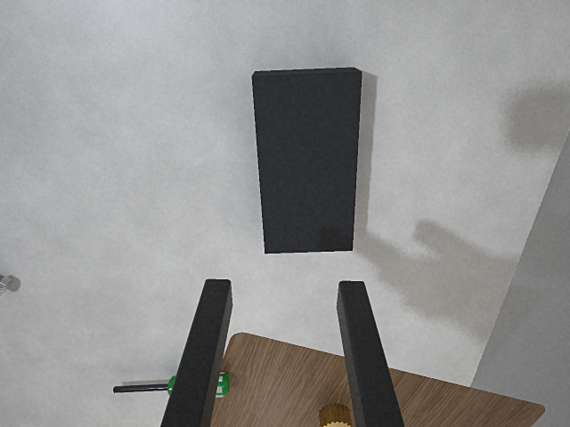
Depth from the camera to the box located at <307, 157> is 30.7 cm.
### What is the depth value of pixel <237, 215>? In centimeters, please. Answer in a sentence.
Relative to the camera, pixel <237, 215> sits at a depth of 37.4 cm.

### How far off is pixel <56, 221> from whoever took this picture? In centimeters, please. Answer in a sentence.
The scene depth at pixel <56, 221> is 37.7 cm.

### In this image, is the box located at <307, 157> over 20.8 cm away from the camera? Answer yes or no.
Yes

